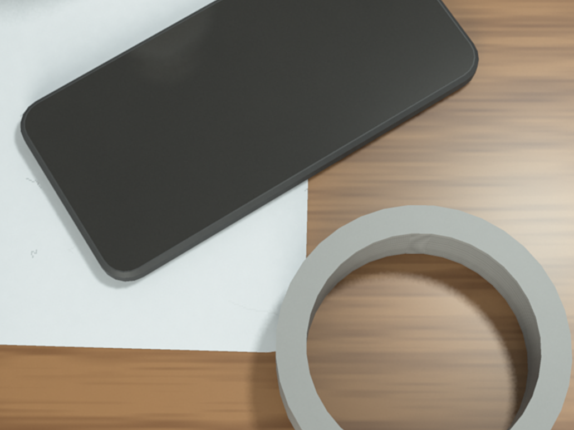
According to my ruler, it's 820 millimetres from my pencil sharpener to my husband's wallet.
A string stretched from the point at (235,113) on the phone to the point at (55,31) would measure 77 millimetres.
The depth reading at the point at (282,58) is 467 millimetres.
